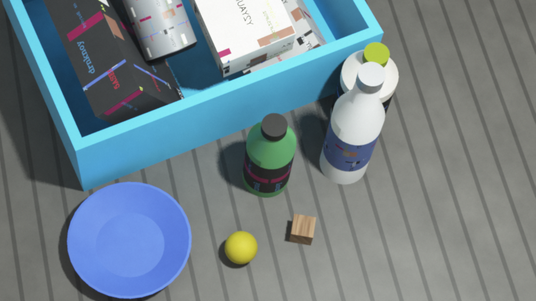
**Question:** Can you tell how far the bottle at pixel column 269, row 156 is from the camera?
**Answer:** I'd say 1.27 m.

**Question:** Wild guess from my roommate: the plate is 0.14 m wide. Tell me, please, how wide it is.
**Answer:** I'd say 0.15 m.

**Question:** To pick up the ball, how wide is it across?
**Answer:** I'd estimate 0.04 m.

